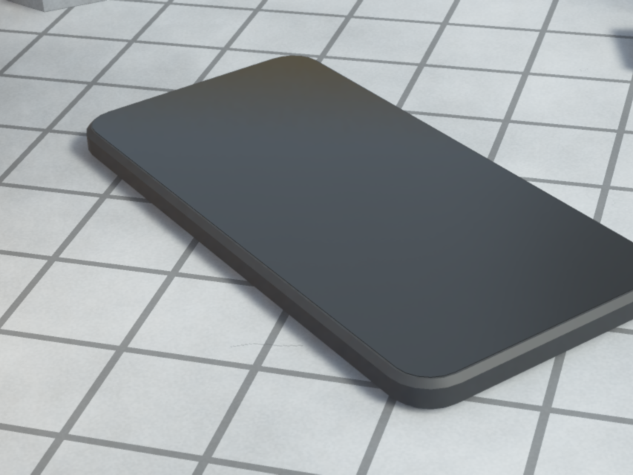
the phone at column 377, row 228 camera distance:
367 millimeters
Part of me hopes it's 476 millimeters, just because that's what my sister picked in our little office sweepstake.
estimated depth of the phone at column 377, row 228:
367 millimeters
